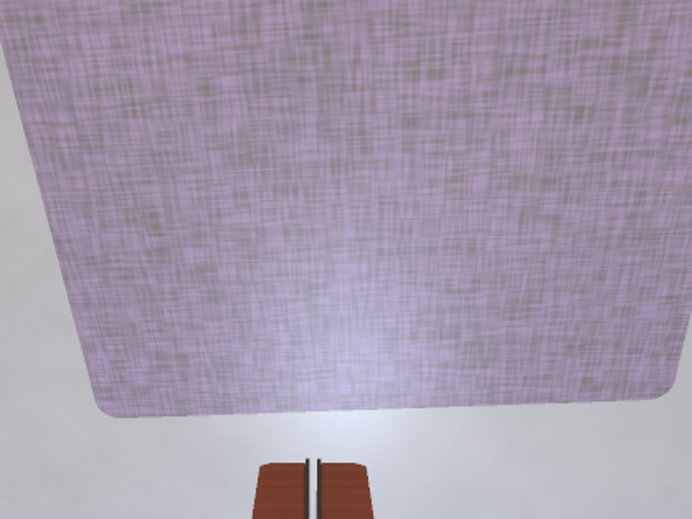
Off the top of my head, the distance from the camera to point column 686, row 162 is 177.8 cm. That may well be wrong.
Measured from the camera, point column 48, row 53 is 26.7 cm away.
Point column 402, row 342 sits 33.7 cm from the camera.
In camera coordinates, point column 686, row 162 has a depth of 29.5 cm.
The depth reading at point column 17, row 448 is 36.6 cm.
